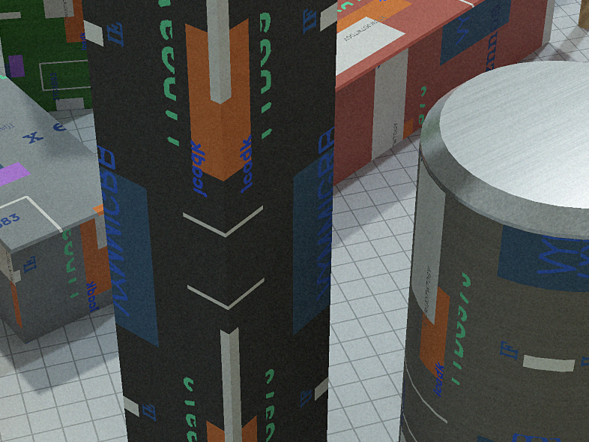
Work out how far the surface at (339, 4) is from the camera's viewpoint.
522 mm
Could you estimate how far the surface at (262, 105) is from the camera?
303 mm
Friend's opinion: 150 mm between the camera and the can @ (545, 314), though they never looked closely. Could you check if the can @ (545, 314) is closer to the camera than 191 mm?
no
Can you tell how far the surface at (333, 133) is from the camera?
332 mm
